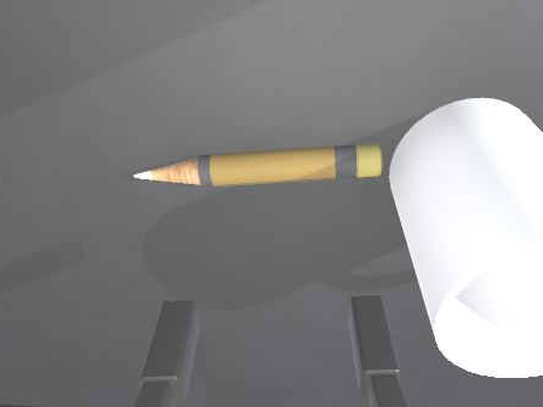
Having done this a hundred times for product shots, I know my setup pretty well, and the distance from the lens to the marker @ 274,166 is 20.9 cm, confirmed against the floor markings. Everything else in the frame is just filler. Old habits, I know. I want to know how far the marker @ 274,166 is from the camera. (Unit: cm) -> 20.9 cm
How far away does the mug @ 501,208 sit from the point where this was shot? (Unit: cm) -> 13.6 cm
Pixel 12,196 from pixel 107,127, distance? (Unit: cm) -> 7.5 cm
